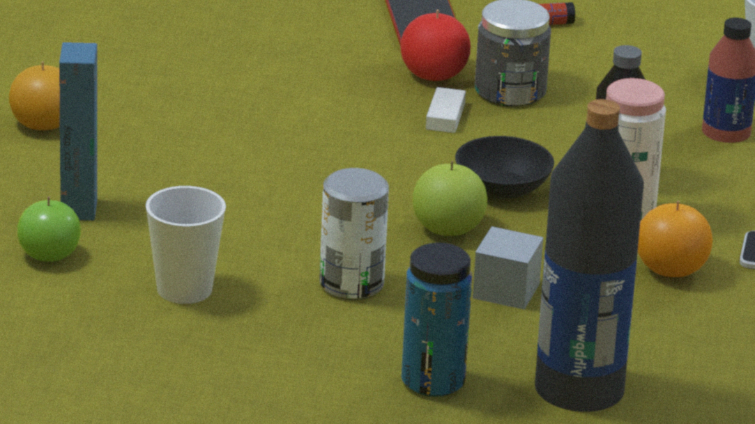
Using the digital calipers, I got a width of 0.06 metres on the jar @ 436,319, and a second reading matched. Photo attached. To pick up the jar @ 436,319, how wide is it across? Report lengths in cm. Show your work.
Real size ≈ 6.0 cm (your figure)
Answer: 6.0 cm
